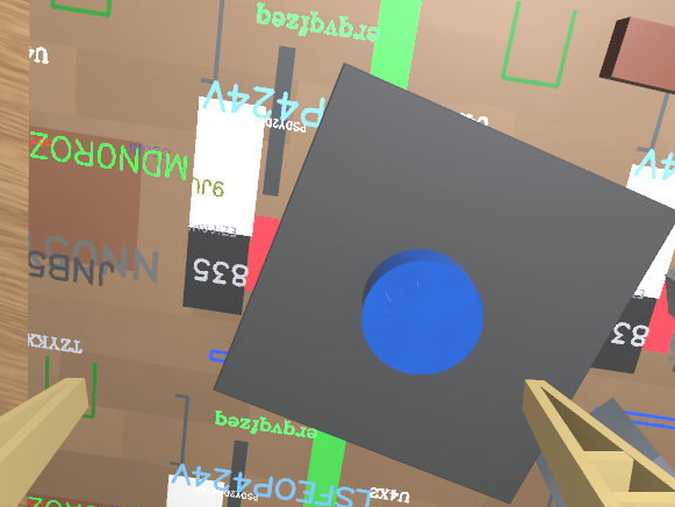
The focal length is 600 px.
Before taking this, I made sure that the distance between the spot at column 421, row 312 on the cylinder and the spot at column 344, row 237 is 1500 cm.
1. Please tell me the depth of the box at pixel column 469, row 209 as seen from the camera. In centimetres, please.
approximately 27.7 cm
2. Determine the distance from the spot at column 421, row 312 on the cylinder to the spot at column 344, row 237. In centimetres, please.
1500 cm can't be right. It looks like about 5 cm.
